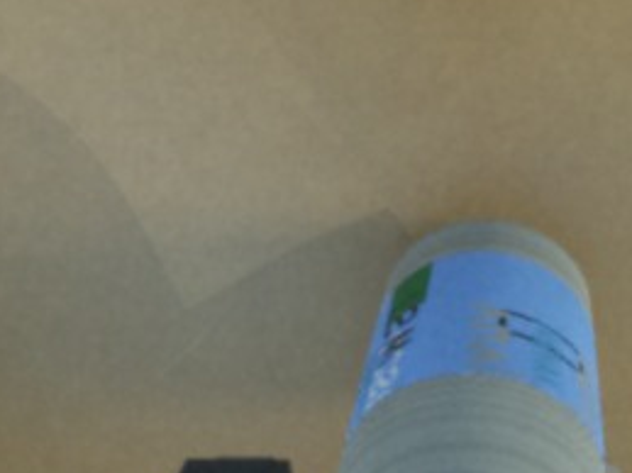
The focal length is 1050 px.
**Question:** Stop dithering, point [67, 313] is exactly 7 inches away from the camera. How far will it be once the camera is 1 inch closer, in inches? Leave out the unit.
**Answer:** 6

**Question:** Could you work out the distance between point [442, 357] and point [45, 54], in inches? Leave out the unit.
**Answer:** 3

